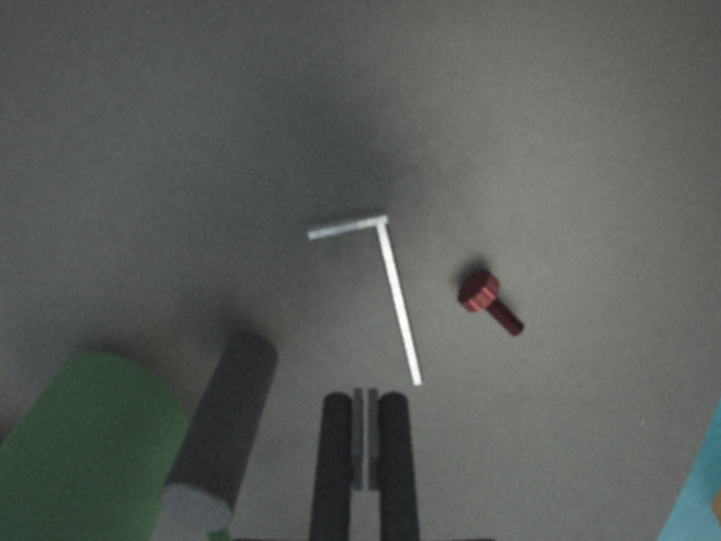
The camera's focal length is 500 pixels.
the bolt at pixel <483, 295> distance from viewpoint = 149 millimeters
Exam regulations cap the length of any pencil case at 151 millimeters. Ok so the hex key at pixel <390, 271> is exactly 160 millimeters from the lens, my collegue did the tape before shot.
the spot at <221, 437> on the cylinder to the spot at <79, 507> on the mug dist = 56 millimeters
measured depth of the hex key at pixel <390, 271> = 160 millimeters
